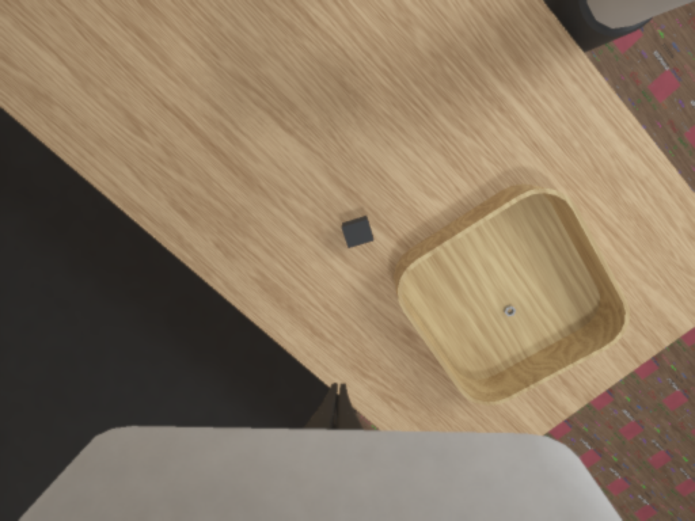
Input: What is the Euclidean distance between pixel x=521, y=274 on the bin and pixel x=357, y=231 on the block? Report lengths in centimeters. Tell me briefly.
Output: My estimate is 22.3cm.
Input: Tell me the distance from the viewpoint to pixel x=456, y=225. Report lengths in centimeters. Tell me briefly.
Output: I'd say 46cm.
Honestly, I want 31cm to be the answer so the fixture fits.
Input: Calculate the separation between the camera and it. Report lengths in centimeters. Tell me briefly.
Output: Pixel x=456, y=225 sits about 46cm away.
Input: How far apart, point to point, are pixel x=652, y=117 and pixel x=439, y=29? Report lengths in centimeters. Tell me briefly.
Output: About 110.1cm.
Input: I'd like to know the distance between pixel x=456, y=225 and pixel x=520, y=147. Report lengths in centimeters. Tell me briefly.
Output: My estimate is 11.9cm.
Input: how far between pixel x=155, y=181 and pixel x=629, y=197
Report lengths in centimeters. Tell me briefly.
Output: About 58.3cm apart.
